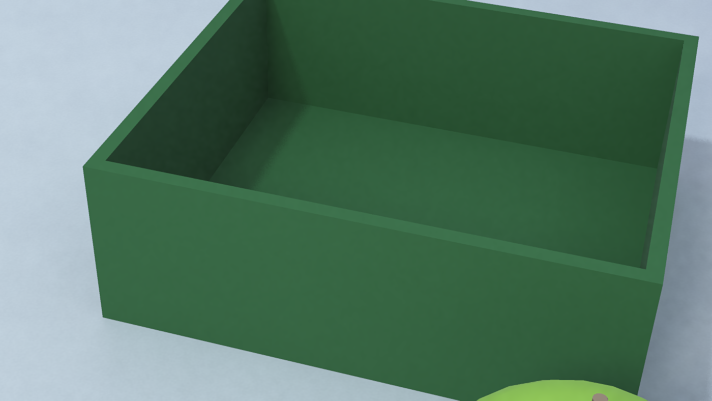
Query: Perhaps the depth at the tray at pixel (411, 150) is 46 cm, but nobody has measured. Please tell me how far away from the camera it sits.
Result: ~36.2 cm
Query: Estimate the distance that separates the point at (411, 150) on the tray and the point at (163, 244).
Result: ~10.6 cm
